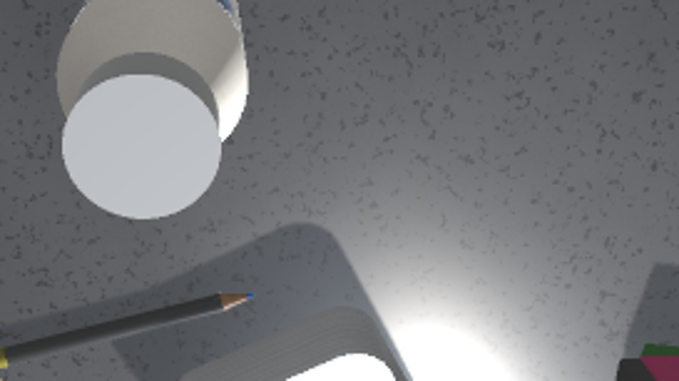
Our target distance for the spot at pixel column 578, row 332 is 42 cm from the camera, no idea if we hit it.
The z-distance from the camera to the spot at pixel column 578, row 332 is 34 cm.
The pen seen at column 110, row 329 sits 30 cm from the camera.
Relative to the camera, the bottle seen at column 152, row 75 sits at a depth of 15 cm.
